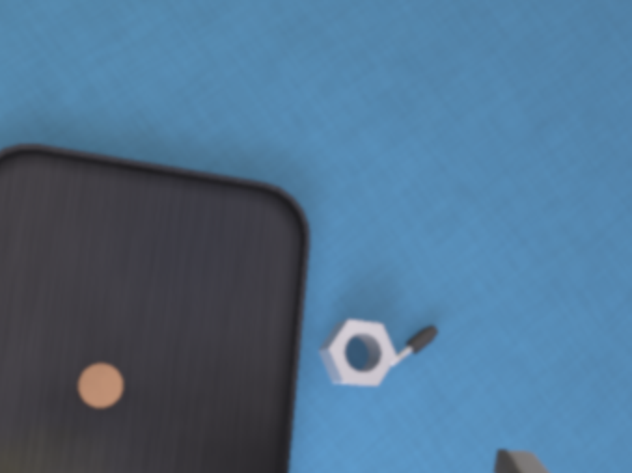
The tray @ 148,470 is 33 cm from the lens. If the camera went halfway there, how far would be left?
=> 16.5 cm
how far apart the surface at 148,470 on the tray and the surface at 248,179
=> 15.4 cm
